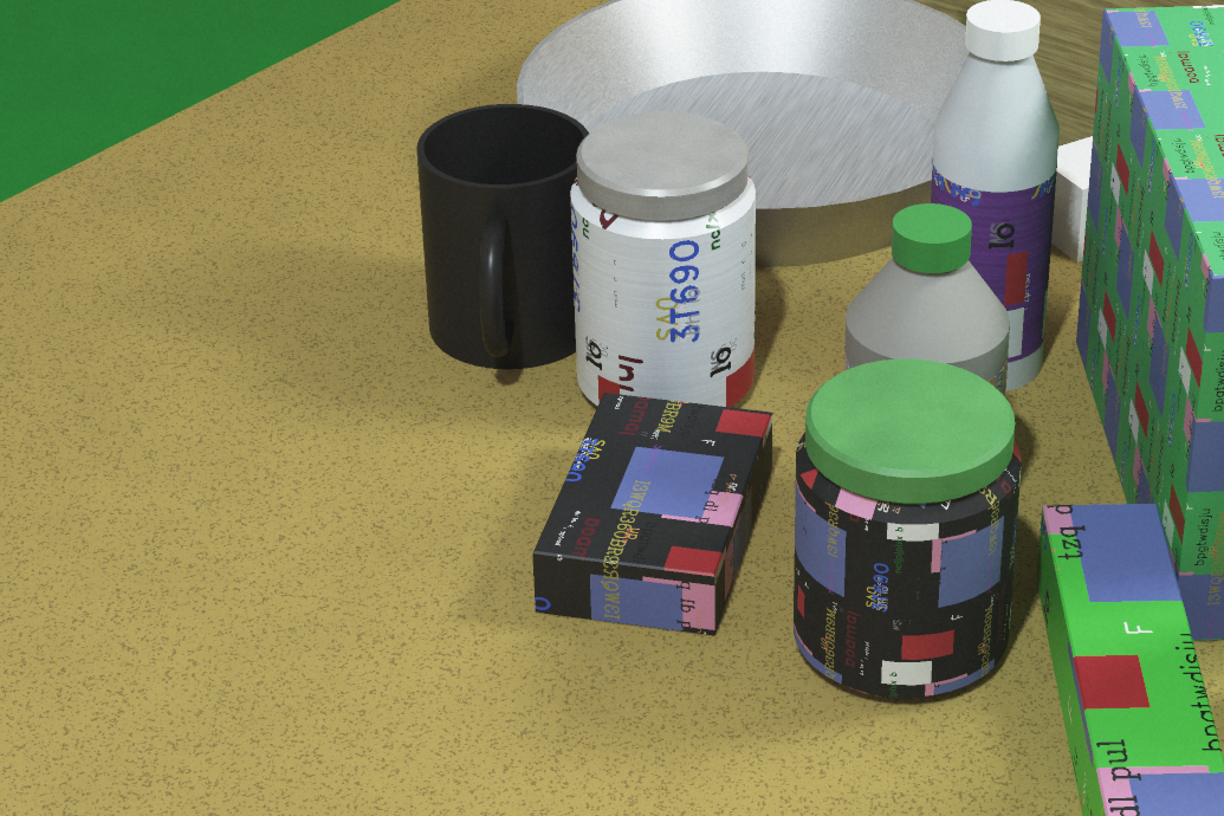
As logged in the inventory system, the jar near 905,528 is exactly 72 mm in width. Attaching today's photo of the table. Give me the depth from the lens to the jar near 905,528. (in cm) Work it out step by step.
Physical size ≈ 7.2 cm (as stated)
Opposite edges: (795, 526), (1016, 531)
Size in the image = sqrt((1016 - 795)^2 + (531 - 526)^2) = 221 px
Focal length ≈ 2850 px
Distance from the camera = focal length * physical size / size in the image = 2850 * 7.2 / 221 = 92.9 cm
